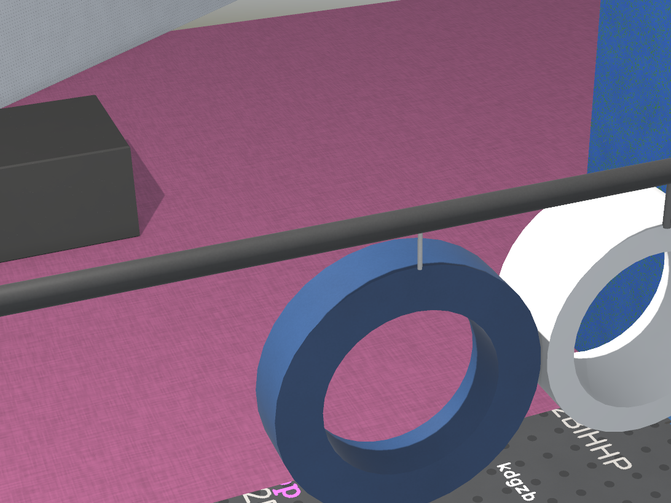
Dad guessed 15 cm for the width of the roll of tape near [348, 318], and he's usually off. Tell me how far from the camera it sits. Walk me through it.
Physical size: about 11.3 cm
Edge pixels: (293, 478), (497, 274)
Size in the image = sqrt((497 - 293)^2 + (478 - 274)^2) = 288 px
Focal length: about 1260 px
Depth = focal length * physical size / size in the image = 1260 * 11.3 / 288 = 49.4 cm
